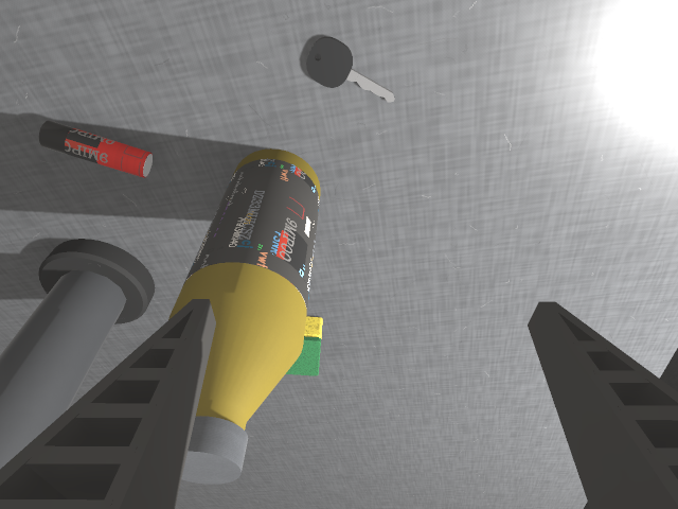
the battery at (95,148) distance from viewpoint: 265 millimeters
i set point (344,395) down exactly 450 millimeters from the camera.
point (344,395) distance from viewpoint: 450 millimeters
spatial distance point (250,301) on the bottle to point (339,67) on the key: 140 millimeters
